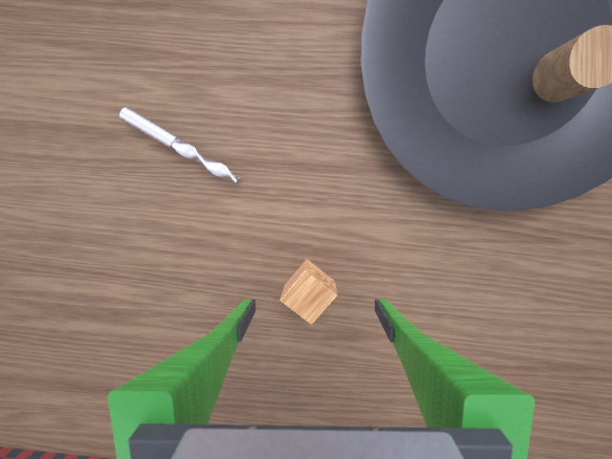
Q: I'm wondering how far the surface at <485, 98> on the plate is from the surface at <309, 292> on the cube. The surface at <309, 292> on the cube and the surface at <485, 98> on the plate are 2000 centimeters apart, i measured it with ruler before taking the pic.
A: About 18.3 centimeters, going by the photo. Is 2000 centimeters a typo?
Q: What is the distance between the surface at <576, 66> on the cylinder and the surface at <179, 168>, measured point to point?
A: 26.6 centimeters
